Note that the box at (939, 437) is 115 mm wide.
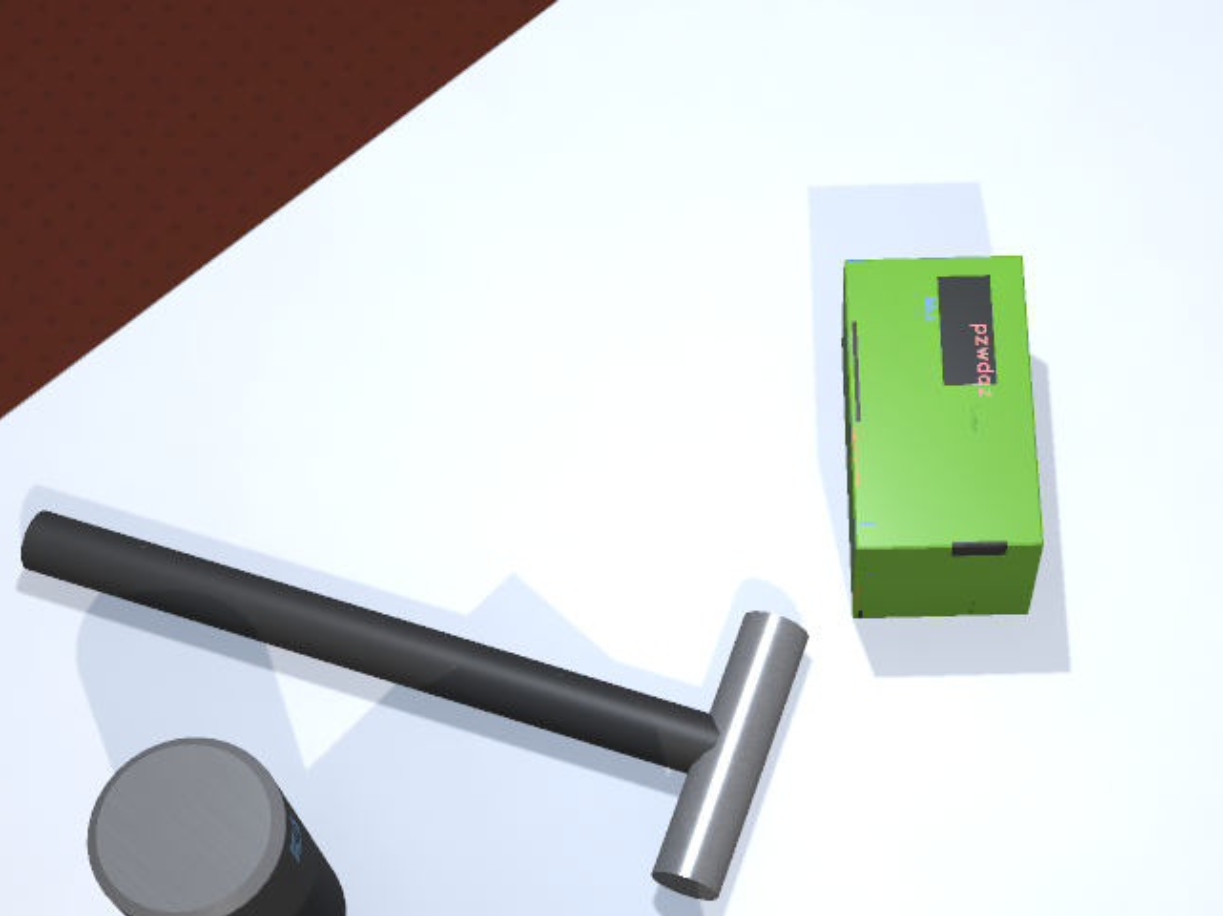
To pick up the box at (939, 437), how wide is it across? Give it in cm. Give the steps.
True size ~ 11.5 cm, as given
So the width is 11.5 cm.
